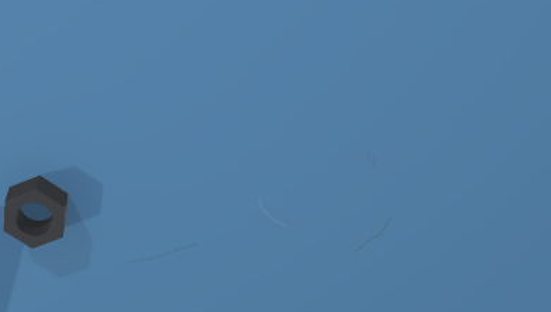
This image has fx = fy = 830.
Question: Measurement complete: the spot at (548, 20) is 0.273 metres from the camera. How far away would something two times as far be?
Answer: 0.546 metres.

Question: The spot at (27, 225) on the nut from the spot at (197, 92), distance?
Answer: 0.074 metres.

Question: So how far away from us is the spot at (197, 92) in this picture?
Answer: 0.267 metres.

